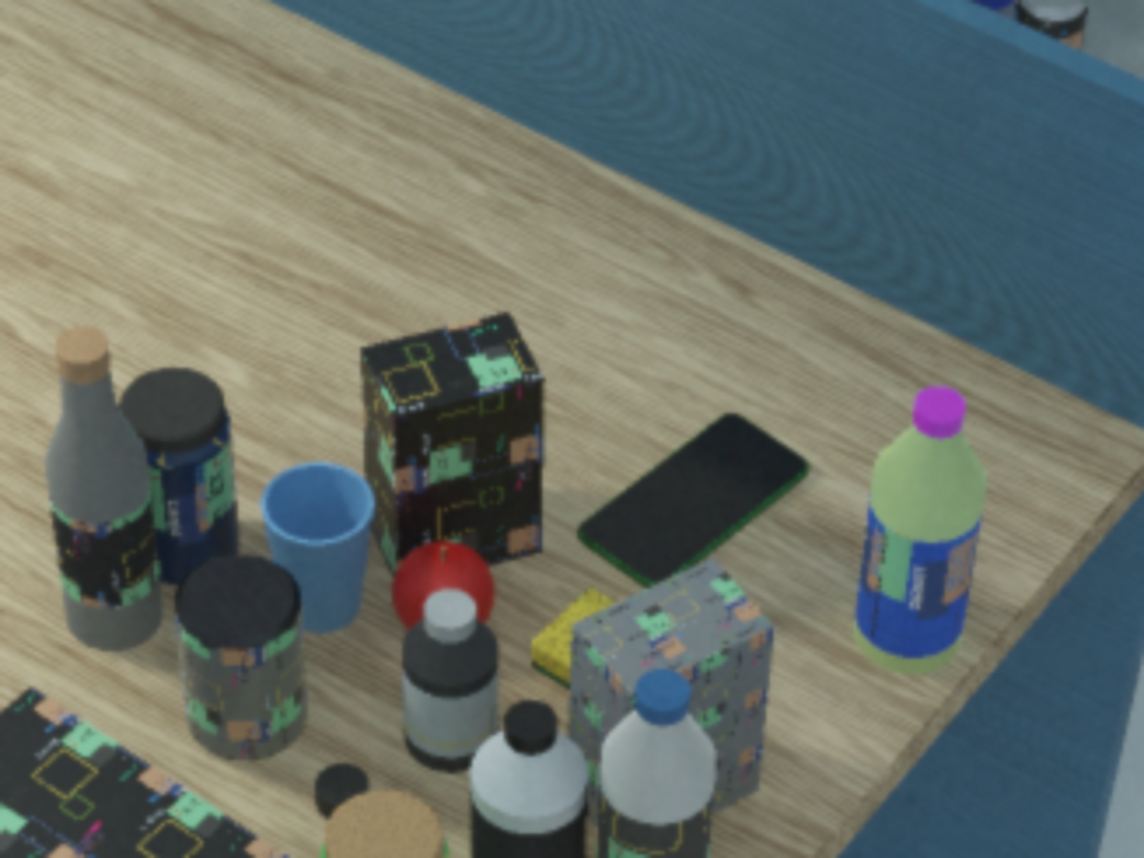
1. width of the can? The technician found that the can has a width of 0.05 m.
0.05 m
